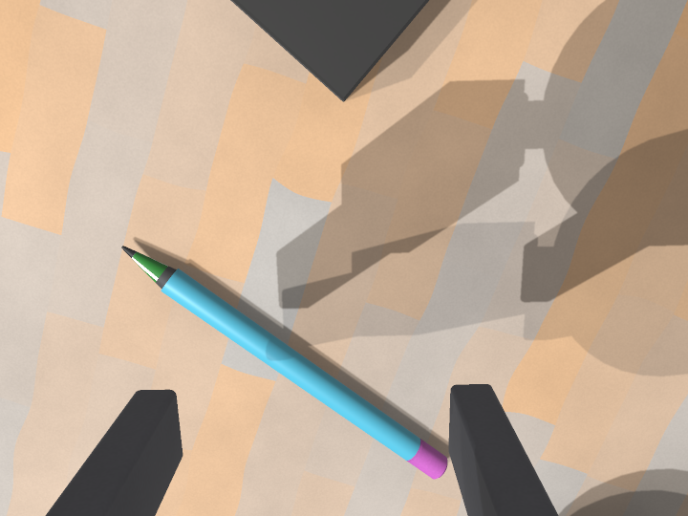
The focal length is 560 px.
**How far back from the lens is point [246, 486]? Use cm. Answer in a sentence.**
The camera is 22.5 cm from point [246, 486].

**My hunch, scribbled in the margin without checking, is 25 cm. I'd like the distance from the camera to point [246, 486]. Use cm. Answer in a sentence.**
It's roughly 22.5 cm from the lens.

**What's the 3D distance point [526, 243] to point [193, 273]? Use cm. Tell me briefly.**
11.9 cm or so.

